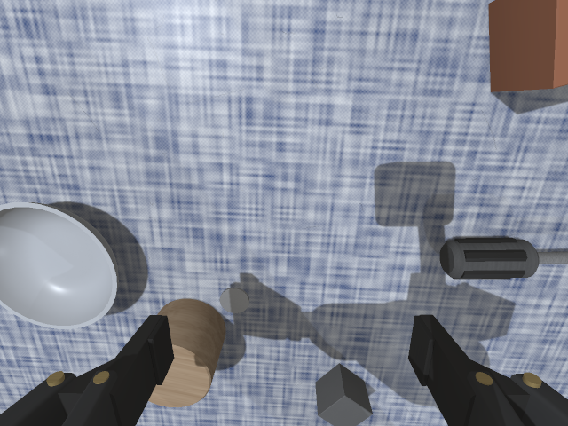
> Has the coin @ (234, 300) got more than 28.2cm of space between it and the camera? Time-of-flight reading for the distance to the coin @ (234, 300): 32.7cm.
yes
